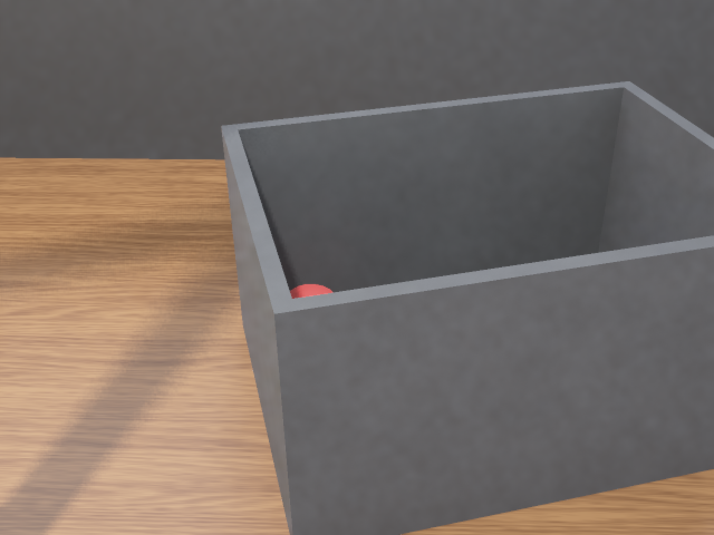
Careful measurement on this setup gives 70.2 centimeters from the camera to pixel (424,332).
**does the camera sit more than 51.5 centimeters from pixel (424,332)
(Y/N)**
Y

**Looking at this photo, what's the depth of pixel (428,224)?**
108.6 centimeters.

